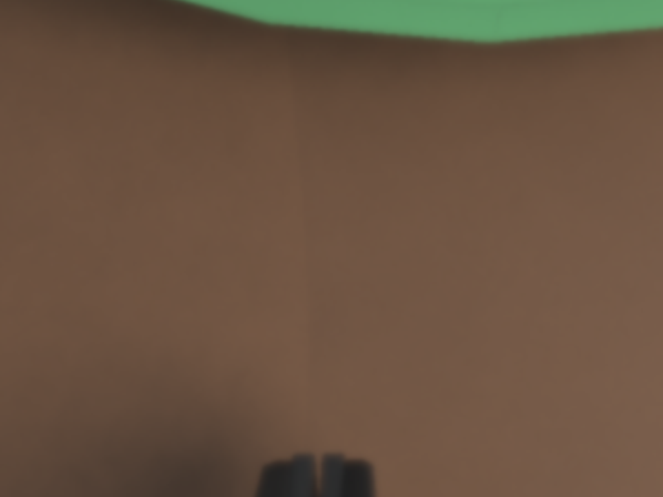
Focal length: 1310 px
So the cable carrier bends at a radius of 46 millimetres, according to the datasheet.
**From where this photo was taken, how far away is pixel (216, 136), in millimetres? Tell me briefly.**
About 154 millimetres from the camera.

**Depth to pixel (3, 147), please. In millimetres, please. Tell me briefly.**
Somewhere near 158 millimetres.

